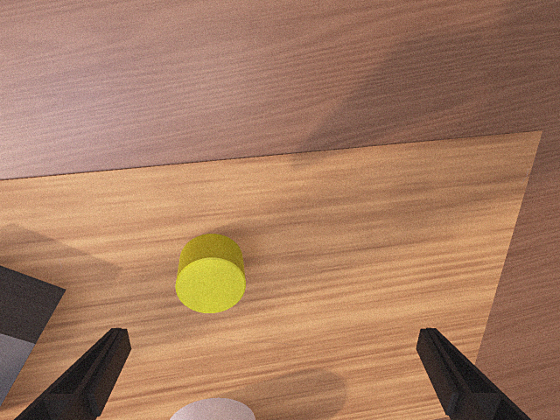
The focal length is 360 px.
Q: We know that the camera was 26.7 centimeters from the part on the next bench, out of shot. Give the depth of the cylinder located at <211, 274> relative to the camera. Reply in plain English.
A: Relative to the camera, the cylinder located at <211, 274> sits at a depth of 19.7 centimeters.
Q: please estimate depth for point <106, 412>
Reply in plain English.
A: Relative to the camera, point <106, 412> sits at a depth of 27 centimeters.
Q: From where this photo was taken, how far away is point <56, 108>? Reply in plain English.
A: Measured from the camera, point <56, 108> is 17.5 centimeters away.
